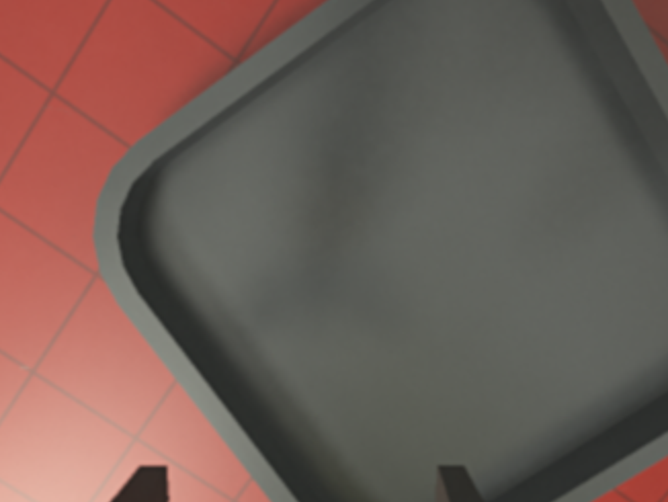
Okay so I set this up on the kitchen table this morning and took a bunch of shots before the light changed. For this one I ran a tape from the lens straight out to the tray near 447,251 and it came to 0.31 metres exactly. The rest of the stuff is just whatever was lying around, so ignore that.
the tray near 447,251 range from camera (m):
0.31
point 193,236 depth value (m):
0.31
